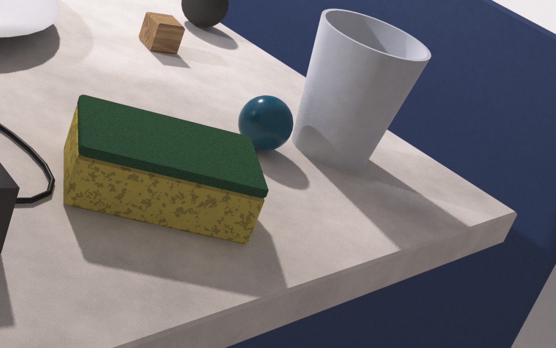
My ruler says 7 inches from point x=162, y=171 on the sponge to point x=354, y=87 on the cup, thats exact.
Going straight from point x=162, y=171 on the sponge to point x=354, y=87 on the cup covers 7 inches.
